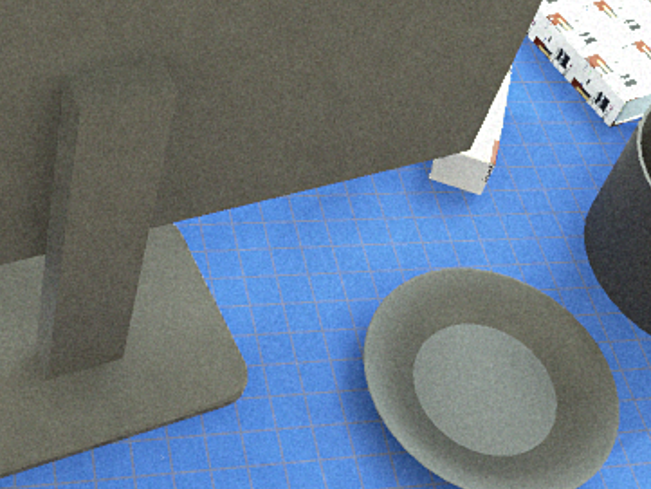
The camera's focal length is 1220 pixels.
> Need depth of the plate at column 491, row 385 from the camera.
Around 0.903m.
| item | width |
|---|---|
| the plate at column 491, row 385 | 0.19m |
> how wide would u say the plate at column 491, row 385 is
0.19m wide.
